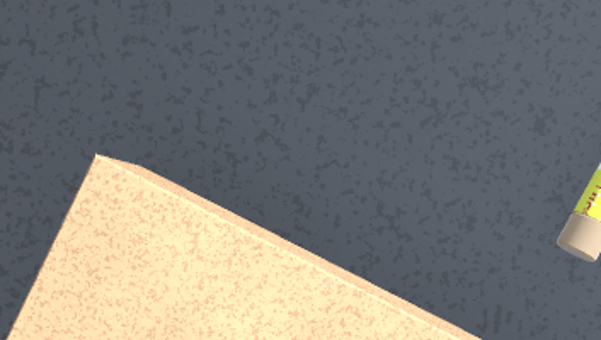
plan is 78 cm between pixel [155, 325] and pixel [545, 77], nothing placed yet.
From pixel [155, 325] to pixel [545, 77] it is 16 cm.
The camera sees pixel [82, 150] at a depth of 25 cm.
